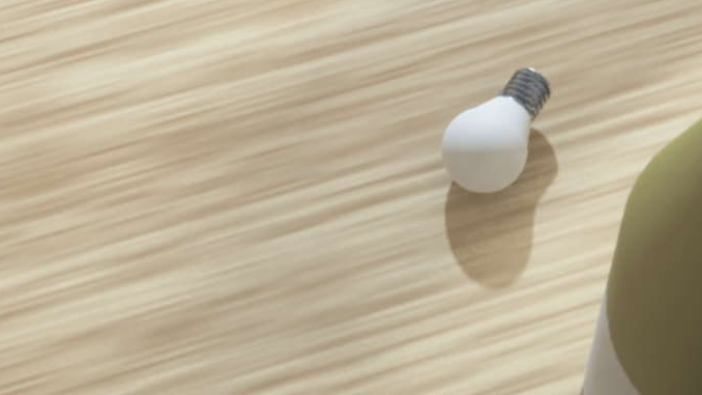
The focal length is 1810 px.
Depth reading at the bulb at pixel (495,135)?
466 mm
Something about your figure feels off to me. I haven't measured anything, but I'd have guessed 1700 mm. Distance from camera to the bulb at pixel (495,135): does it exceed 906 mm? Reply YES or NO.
NO
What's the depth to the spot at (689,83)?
500 mm
